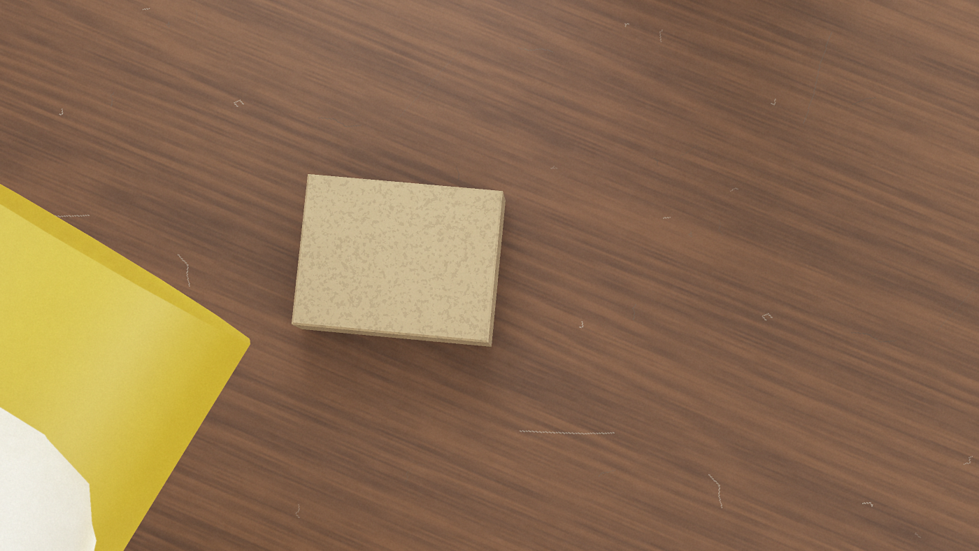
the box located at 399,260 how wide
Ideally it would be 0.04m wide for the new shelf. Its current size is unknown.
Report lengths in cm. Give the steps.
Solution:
Depth ≈ 64.6 cm
Endpoints: (299, 250), (499, 269)
Apparent span = √((499 − 299)² + (269 − 250)²) = 201 px
Focal length ≈ 1670 px
True span = depth × apparent span / focal length = 64.6 × 201 / 1670 = 7.8 cm
